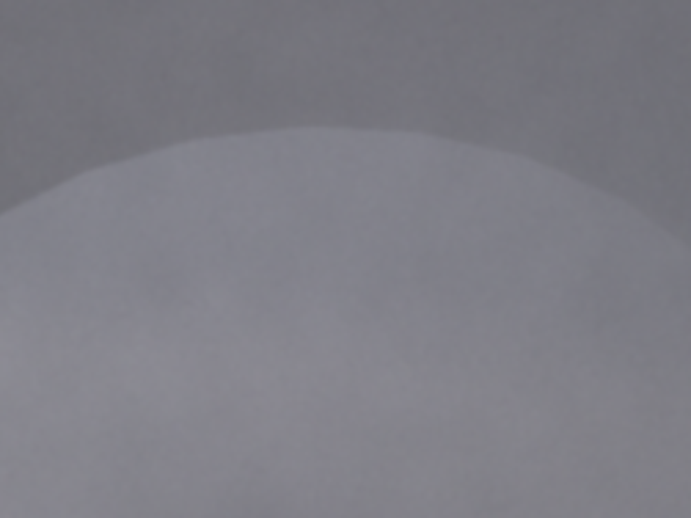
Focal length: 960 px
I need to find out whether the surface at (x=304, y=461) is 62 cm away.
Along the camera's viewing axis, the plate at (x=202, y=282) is 12.2 cm out.
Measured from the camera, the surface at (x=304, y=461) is 13.5 cm away.
